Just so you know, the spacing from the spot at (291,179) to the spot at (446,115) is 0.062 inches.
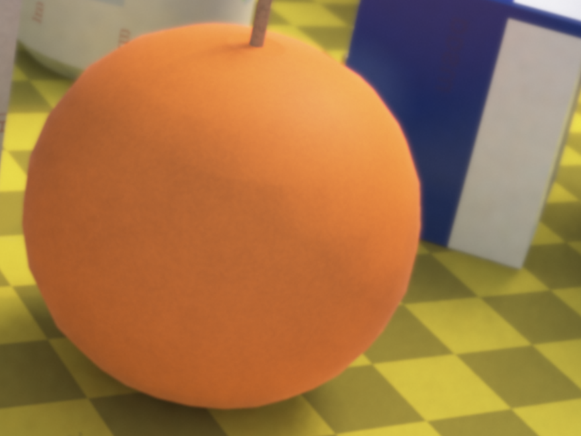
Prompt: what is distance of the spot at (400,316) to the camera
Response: 12.9 inches

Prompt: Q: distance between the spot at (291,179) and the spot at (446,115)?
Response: I think there's been a mix-up: it looks like 4.2 inches, not 0.062 inches.

